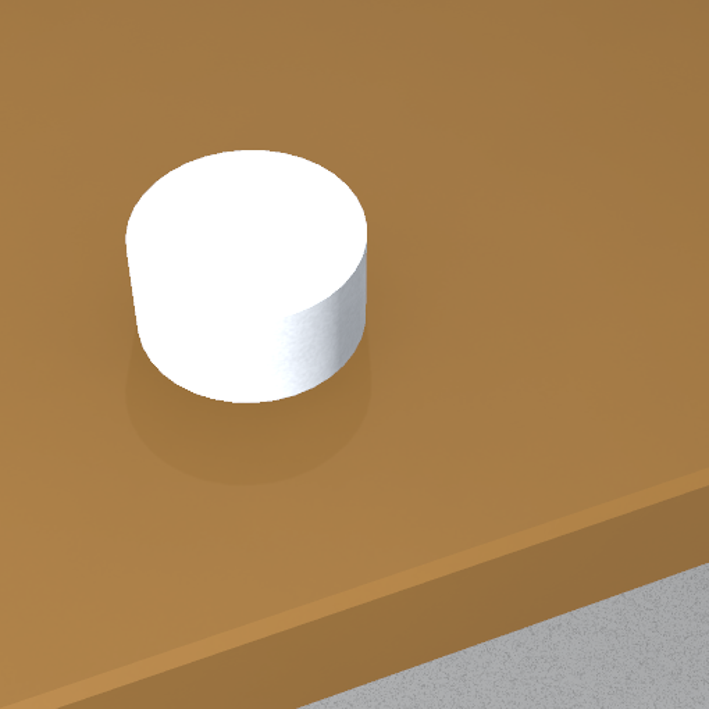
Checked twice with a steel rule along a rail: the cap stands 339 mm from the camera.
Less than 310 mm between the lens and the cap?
No

